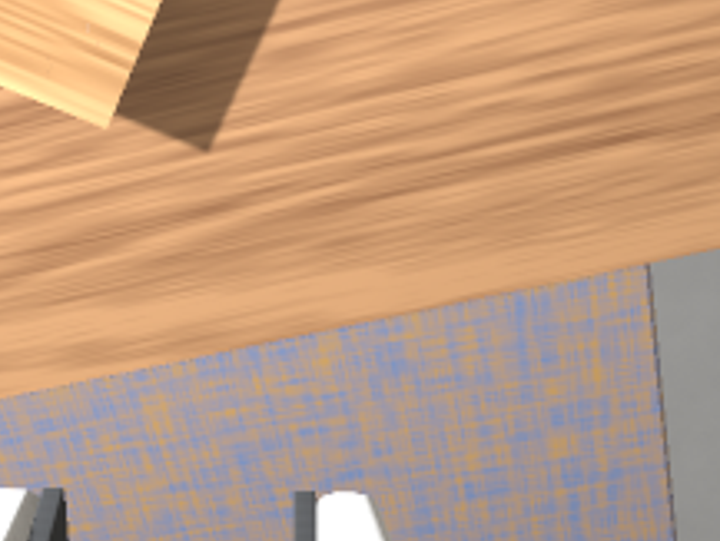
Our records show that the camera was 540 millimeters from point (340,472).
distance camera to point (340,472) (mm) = 540
